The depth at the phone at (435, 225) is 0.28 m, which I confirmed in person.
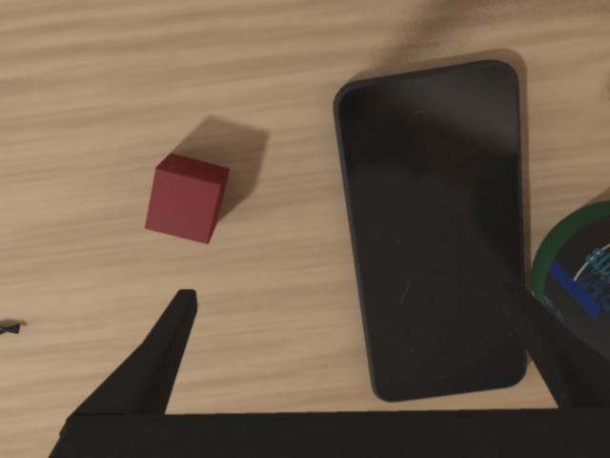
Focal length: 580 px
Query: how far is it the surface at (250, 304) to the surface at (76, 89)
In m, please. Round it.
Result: 0.13 m
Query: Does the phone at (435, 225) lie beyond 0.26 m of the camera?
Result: yep
